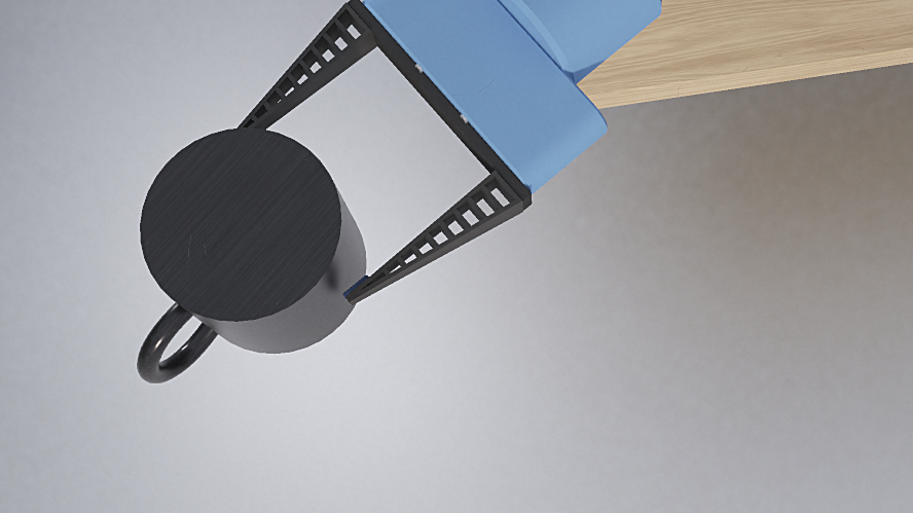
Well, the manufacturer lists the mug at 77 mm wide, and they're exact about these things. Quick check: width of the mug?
77 mm
